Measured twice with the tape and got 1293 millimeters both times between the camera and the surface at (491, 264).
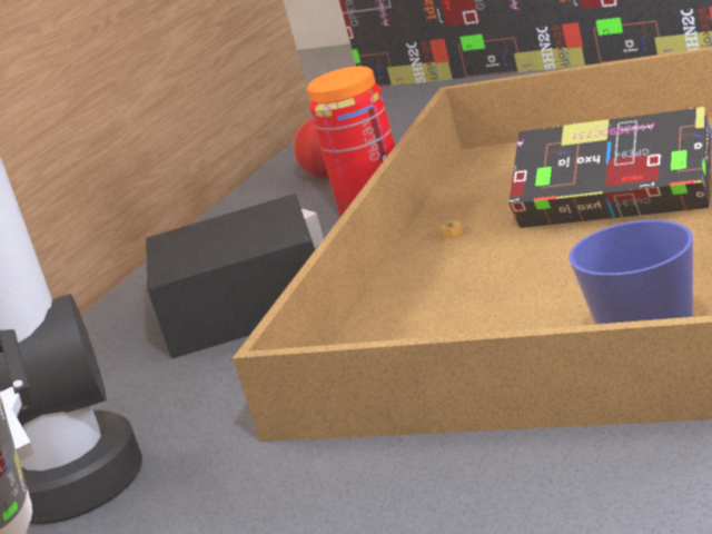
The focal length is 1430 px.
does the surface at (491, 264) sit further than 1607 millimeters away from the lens nope
